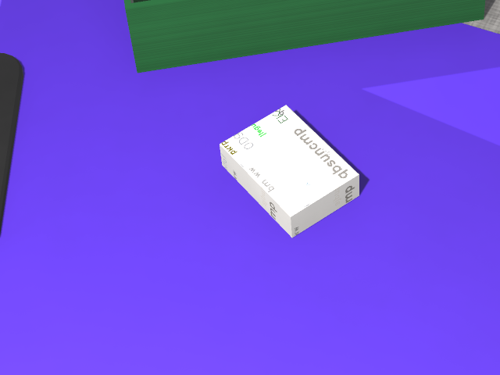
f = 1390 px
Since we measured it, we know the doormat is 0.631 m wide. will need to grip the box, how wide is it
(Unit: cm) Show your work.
Depth ≈ 107.8 cm
Endpoints: (249, 126), (332, 212)
Size in pixels = √((332 - 249)² + (212 - 126)²) = 120 px
True size = depth × size in pixels / focal length = 107.8 × 120 / 1390 = 9.3 cm
